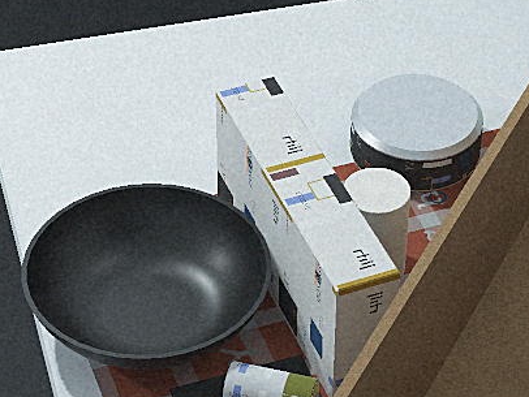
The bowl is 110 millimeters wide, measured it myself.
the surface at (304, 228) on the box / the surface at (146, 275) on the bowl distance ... 106 millimeters
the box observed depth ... 806 millimeters
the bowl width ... 110 millimeters
